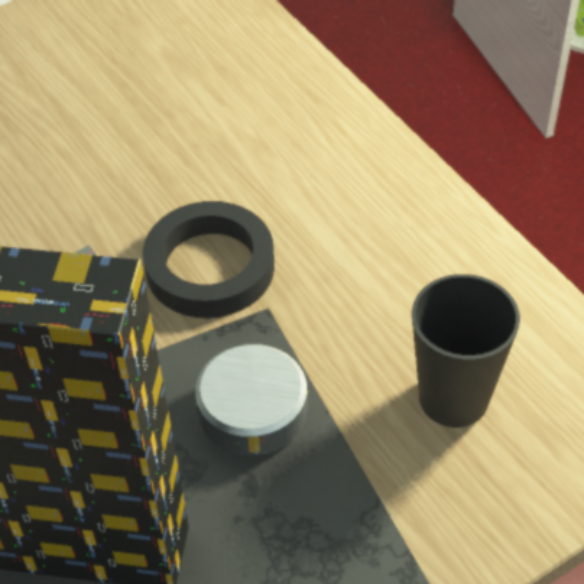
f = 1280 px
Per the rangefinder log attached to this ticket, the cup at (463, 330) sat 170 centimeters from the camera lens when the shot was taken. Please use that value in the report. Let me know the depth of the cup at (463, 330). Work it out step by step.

Distance = 170.0 cm (as stated)
No estimate is needed, so the answer is 170.0 cm.
